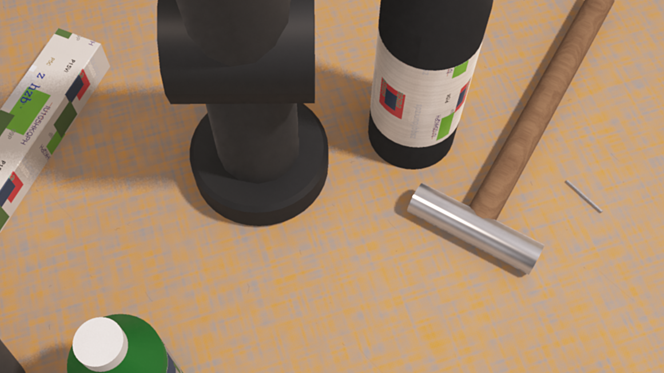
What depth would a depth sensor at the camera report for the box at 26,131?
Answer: The box at 26,131 sits about 0.671 m away.
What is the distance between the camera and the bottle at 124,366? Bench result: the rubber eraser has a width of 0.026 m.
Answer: It's 0.494 m away.
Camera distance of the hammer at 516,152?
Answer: Approximately 0.679 m.
